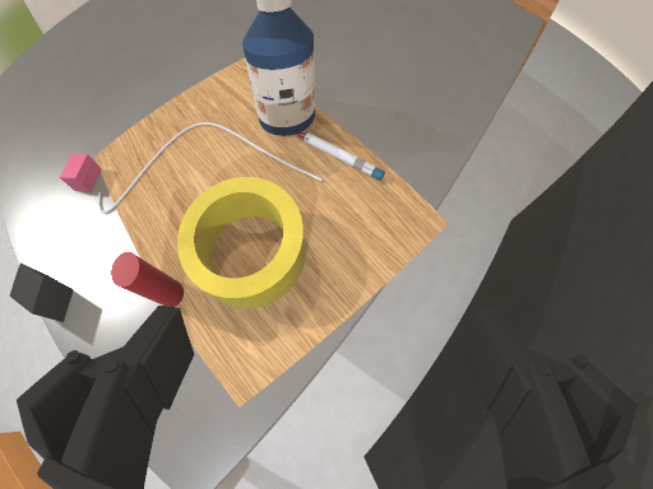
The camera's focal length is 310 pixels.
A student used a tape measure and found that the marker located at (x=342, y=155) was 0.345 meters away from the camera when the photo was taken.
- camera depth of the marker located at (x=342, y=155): 0.345 meters
